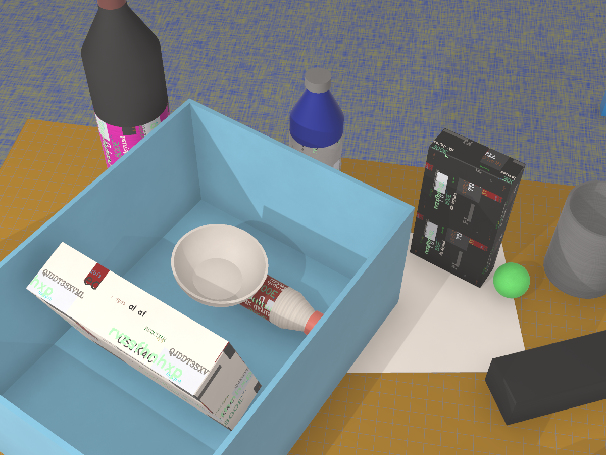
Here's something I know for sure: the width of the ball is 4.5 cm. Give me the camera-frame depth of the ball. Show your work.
Real span = 4.5 cm (your figure)
Edges: (493, 280), (529, 280)
Apparent span = 529 - 493 = 36 px
Focal length ≈ 830 px
Depth = focal length * real span / apparent span = 830 * 4.5 / 36 = 103.8 cm
